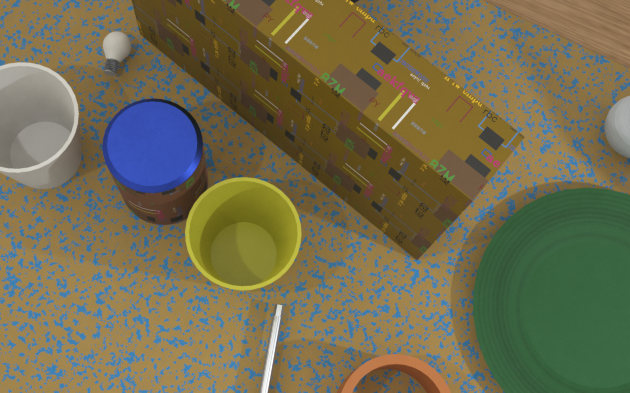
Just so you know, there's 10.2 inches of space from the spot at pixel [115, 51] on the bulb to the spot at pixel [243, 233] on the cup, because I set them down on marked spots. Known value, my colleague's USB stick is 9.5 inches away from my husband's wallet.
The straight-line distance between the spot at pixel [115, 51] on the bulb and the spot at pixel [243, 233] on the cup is 10.2 inches.
